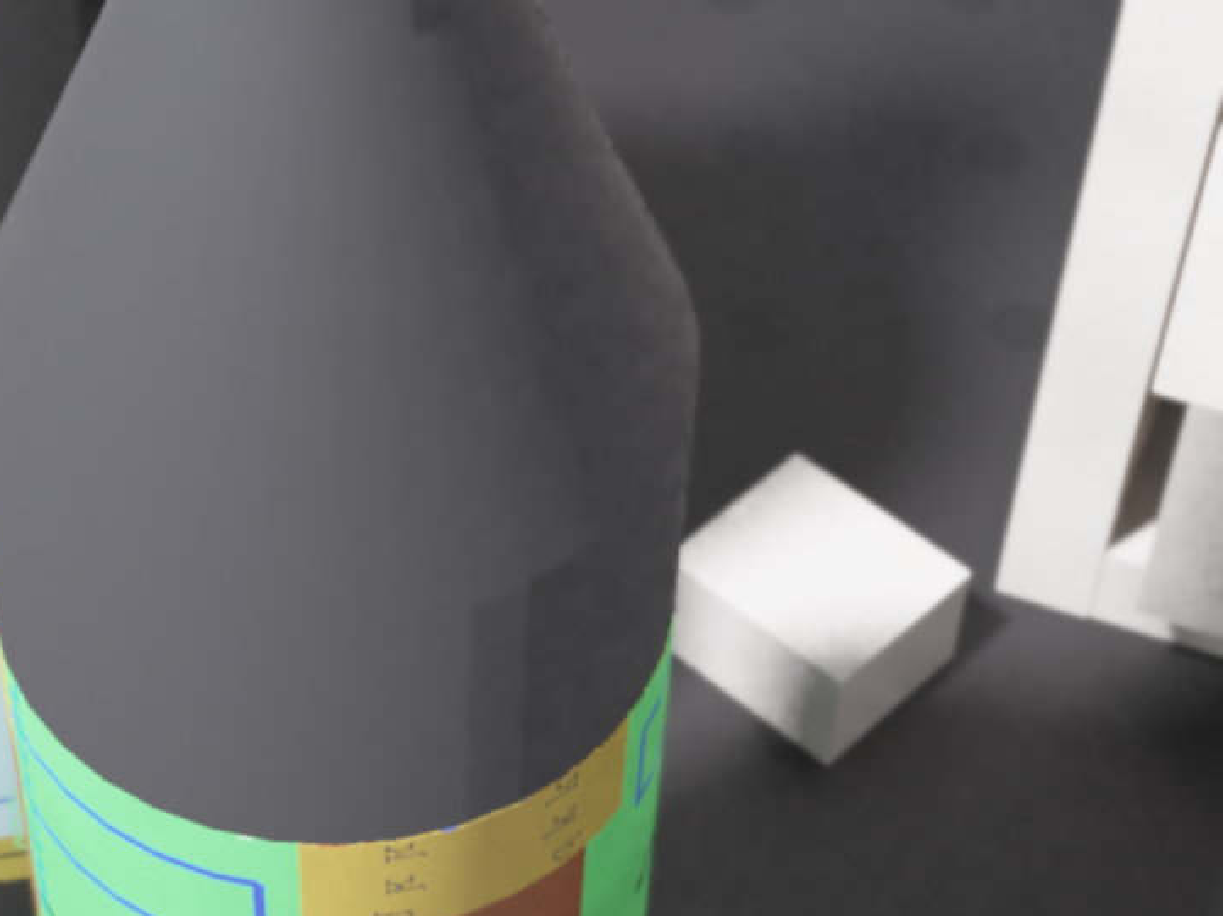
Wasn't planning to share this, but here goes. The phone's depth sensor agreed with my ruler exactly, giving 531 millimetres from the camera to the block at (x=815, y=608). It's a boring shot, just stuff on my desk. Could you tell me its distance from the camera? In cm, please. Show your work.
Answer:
Distance = 53.1 cm (your figure)
There's nothing to calculate: the depth is 53.1 cm.
